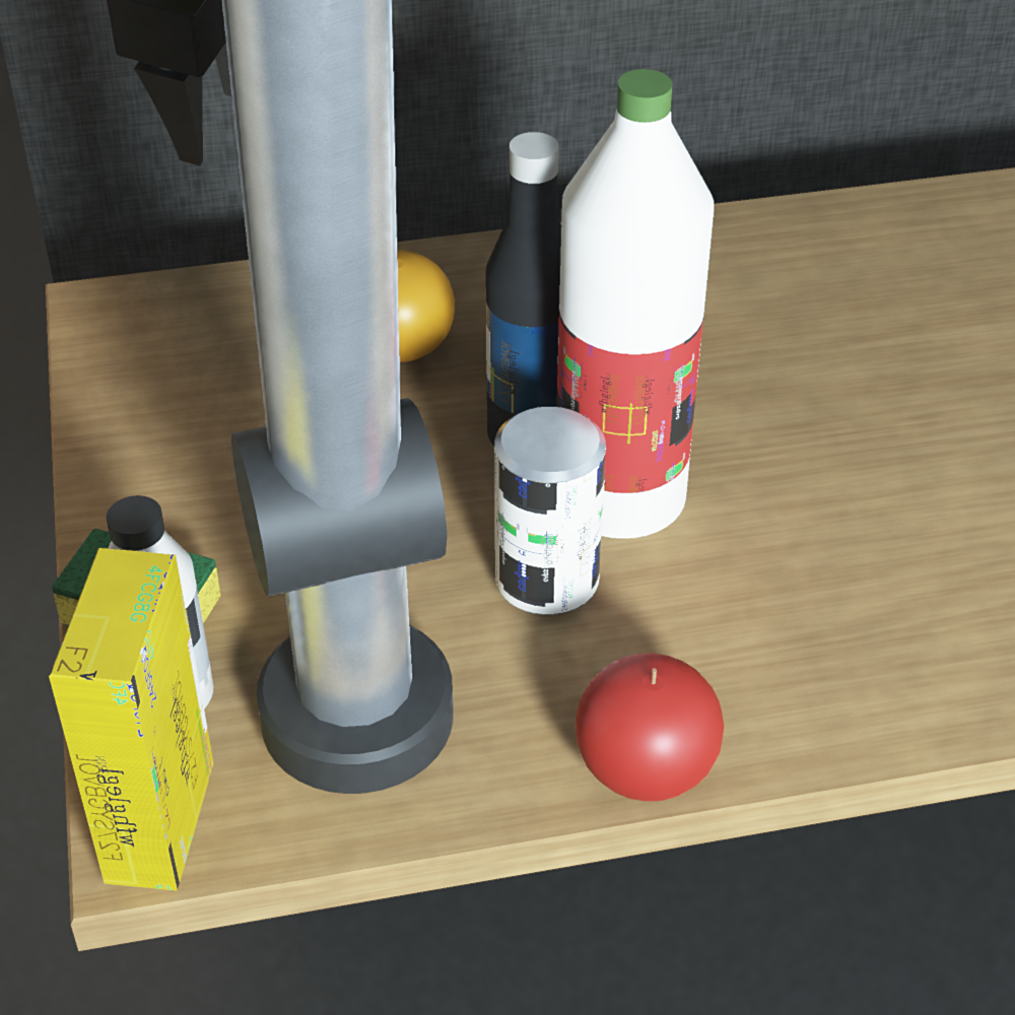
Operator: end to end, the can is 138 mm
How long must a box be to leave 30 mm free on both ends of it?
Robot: It works out to 198 mm.
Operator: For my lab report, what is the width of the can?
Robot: 67 mm
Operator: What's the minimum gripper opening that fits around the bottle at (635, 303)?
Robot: 90 mm
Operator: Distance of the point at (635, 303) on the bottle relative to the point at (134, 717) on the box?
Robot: I get 394 mm.
